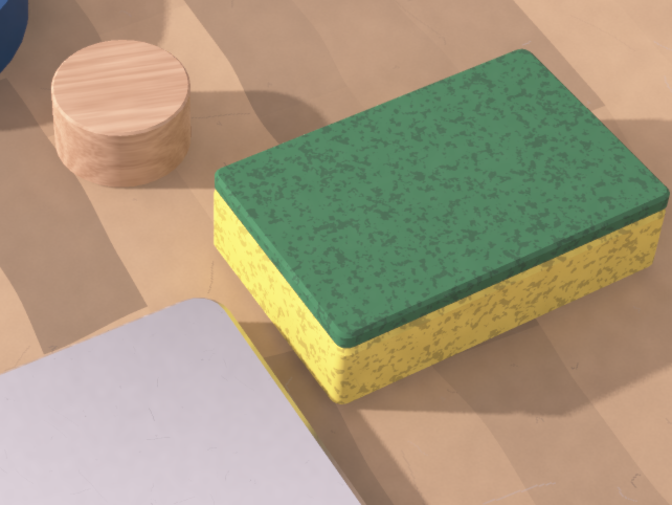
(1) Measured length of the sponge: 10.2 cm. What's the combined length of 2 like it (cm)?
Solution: 20.4 cm.
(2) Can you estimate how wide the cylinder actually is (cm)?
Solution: About 3.7 cm.
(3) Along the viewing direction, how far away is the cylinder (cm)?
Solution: About 52.8 cm.
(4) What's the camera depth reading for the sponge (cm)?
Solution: About 48.8 cm.
